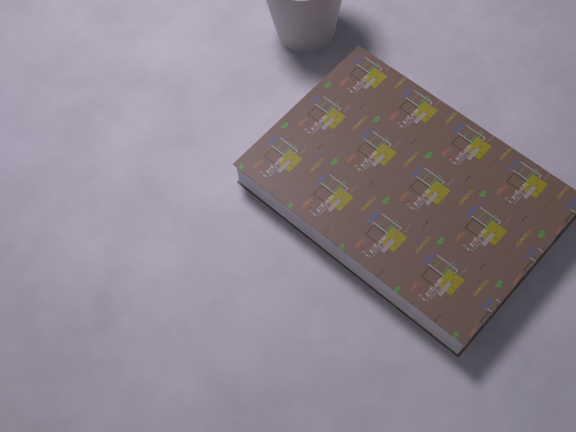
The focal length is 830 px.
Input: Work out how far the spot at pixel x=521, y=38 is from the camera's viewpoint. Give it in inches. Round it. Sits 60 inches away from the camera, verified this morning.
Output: 60 inches
